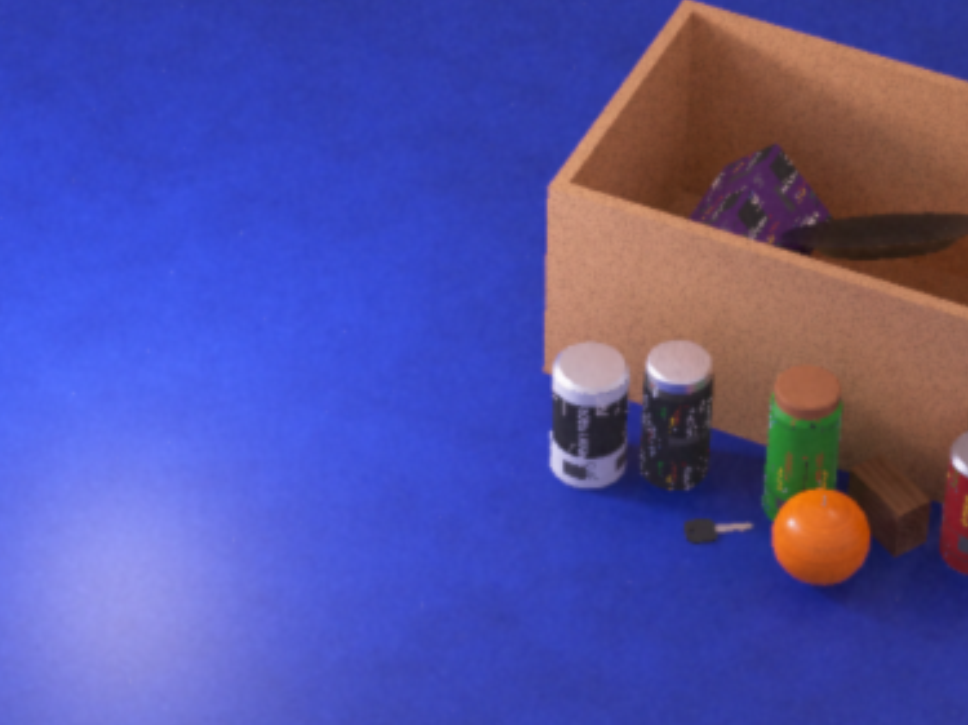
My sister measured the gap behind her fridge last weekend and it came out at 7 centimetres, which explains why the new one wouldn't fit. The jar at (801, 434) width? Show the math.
Depth ≈ 328.3 cm
Edges: (767, 441), (837, 446)
Size in pixels = sqrt((837 - 767)^2 + (446 - 441)^2) = 70 px
Focal length ≈ 3850 px
Actual size = depth * size in pixels / focal length = 328.3 * 70 / 3850 = 6.0 cm
